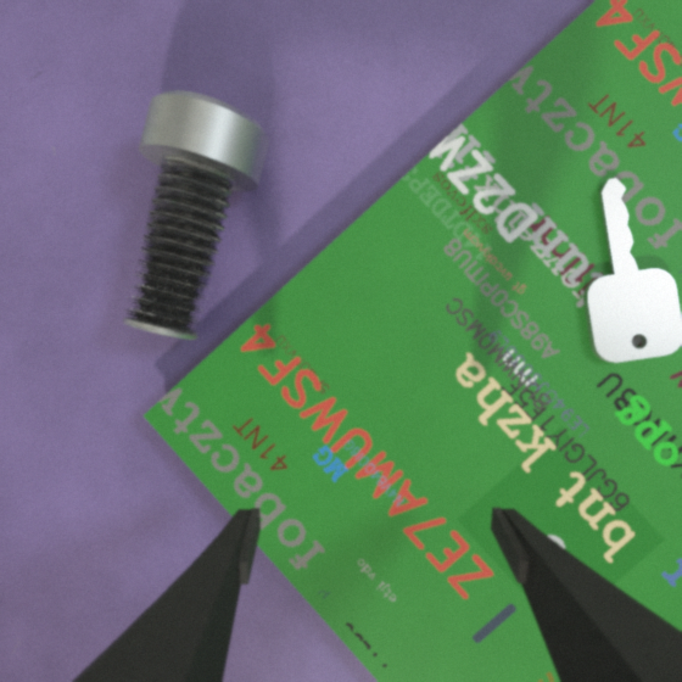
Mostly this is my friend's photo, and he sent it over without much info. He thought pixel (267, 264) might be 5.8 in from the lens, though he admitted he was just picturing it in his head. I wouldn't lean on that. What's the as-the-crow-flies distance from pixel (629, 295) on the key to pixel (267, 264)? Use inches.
3.8
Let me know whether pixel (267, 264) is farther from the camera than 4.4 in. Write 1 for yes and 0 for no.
1
